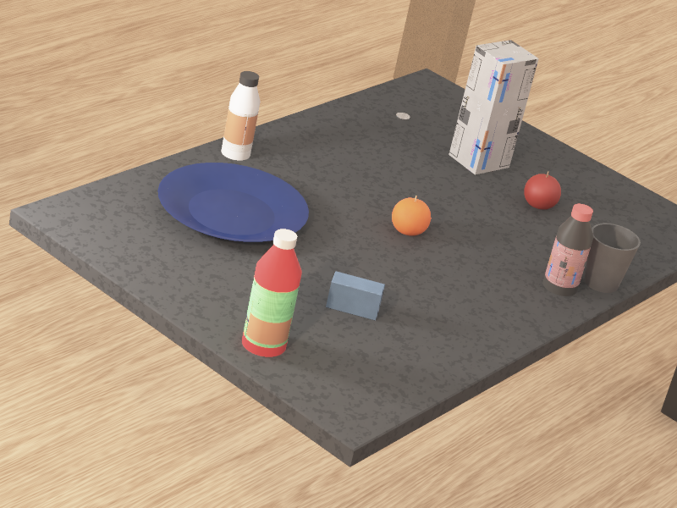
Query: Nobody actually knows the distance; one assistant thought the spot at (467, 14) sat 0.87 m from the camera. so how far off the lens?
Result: 5.15 m
